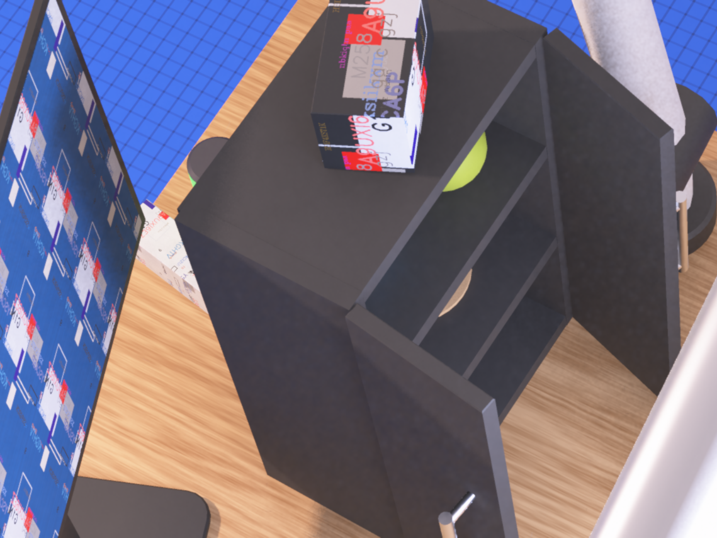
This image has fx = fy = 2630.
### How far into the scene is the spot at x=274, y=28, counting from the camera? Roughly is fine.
approx. 3.4 meters

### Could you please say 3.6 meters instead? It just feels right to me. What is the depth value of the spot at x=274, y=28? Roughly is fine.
approx. 3.4 meters

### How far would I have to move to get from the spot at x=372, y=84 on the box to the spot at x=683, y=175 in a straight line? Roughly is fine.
approx. 0.5 meters

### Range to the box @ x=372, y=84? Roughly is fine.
approx. 1.9 meters

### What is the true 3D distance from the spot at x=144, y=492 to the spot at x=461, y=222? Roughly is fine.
approx. 0.4 meters

